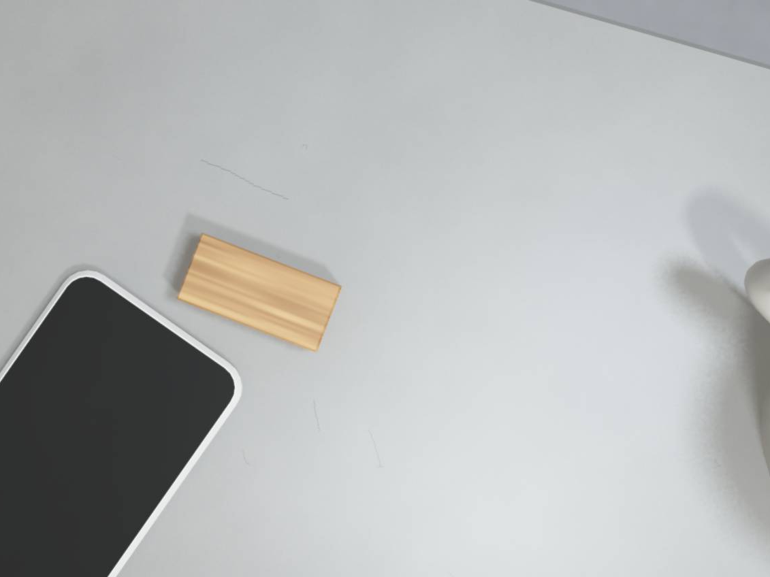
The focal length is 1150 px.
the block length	4.6 cm
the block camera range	35.6 cm
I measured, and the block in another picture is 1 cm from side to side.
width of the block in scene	2.2 cm
